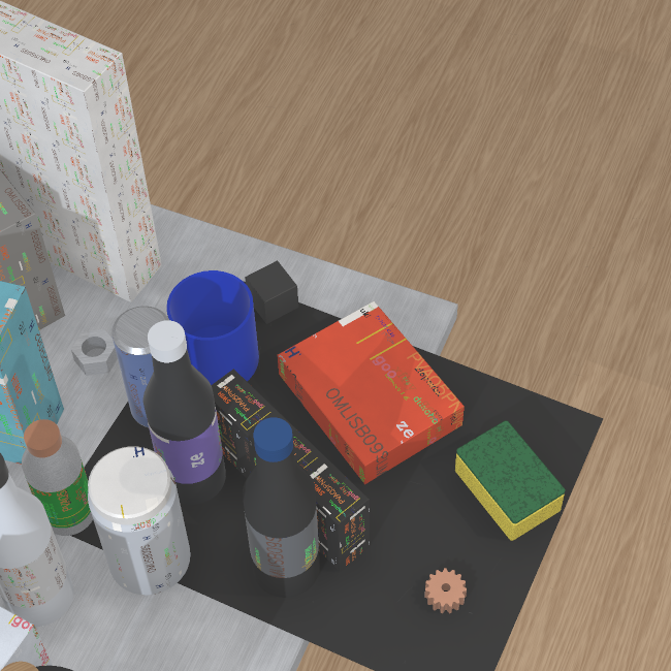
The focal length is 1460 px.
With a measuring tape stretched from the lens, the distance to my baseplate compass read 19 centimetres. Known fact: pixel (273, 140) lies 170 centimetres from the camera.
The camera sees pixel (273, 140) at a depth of 170 centimetres.
